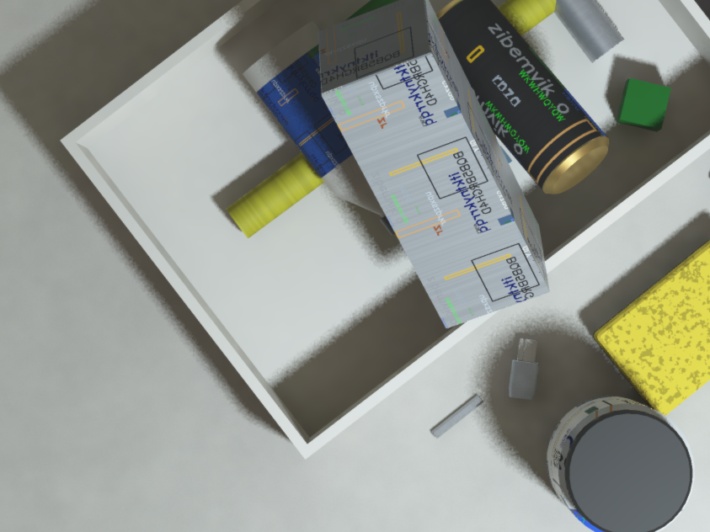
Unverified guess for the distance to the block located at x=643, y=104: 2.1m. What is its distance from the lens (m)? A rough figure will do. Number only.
1.7
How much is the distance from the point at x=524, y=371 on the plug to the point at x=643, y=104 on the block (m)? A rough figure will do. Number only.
0.2
